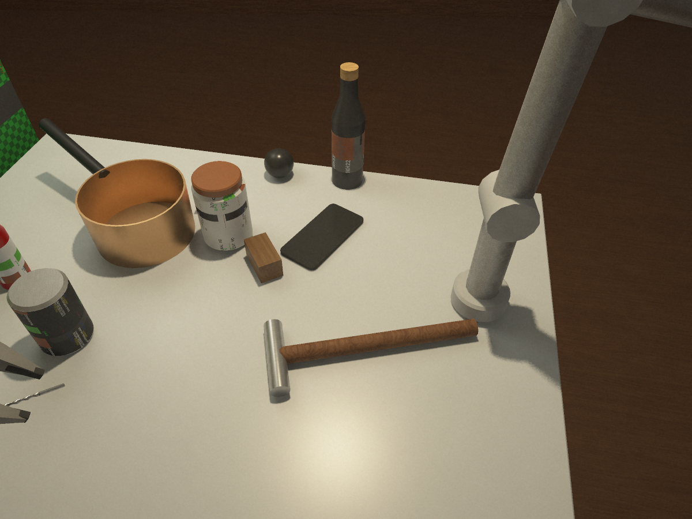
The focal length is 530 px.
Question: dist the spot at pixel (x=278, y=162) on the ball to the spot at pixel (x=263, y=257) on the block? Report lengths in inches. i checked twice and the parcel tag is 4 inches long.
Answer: About 9.3 inches

